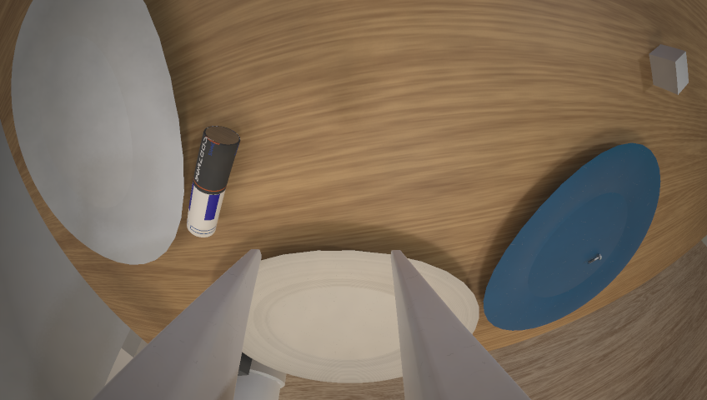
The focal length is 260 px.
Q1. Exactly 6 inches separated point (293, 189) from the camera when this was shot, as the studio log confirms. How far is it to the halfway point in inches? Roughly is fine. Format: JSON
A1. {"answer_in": 3}

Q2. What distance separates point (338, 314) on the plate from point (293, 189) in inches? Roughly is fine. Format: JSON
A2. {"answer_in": 5}

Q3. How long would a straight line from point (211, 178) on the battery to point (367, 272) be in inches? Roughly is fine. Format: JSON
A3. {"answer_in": 5}

